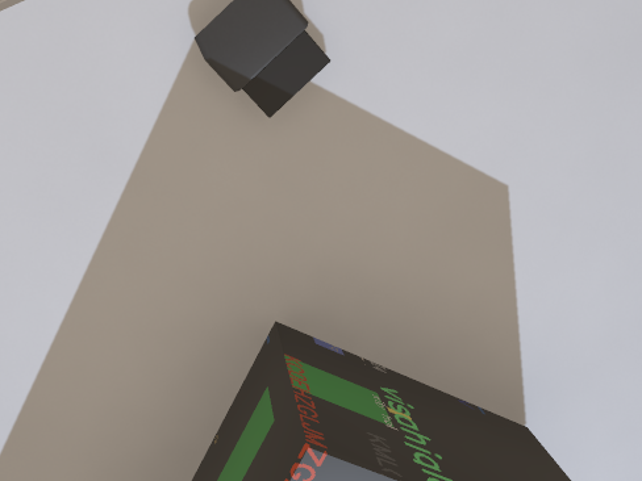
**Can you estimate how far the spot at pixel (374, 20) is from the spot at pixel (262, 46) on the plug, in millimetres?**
33 mm

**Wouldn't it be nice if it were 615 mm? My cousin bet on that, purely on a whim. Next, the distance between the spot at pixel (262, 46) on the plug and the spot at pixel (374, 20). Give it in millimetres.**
33 mm

